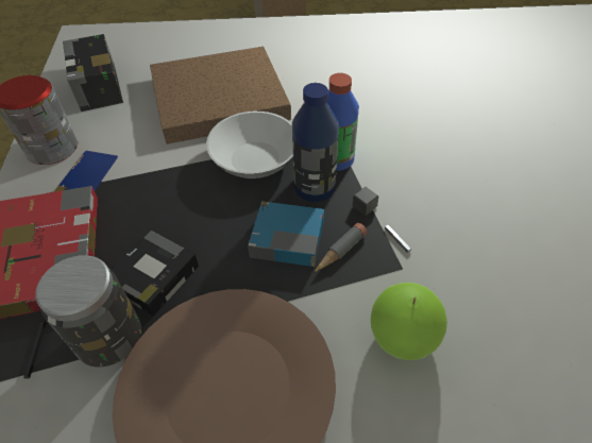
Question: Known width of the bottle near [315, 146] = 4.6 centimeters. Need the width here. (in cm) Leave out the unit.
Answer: 4.6

